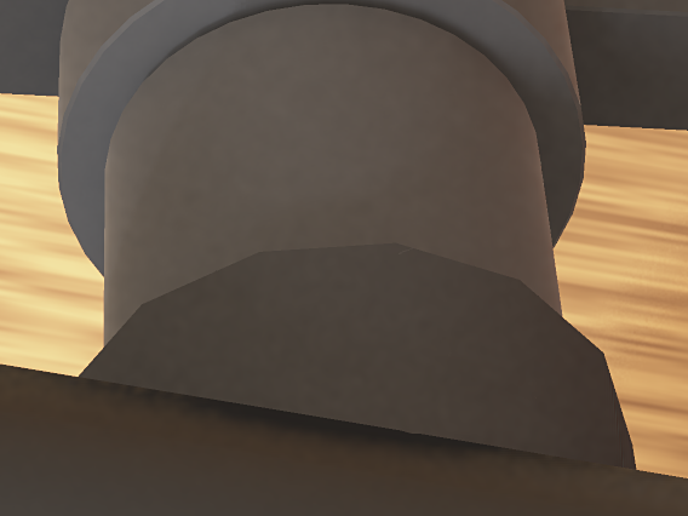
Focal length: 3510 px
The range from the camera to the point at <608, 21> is 22in.
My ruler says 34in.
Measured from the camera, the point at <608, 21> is 34in away.
